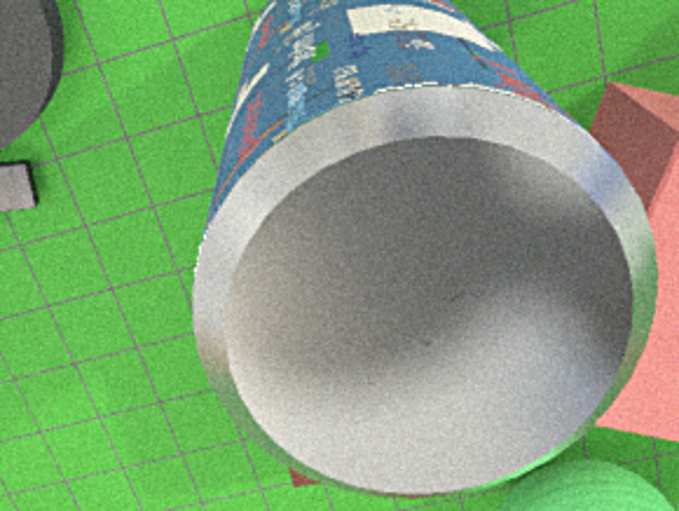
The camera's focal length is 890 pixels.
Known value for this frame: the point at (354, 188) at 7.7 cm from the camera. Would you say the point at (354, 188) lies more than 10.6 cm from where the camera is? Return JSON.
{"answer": false}
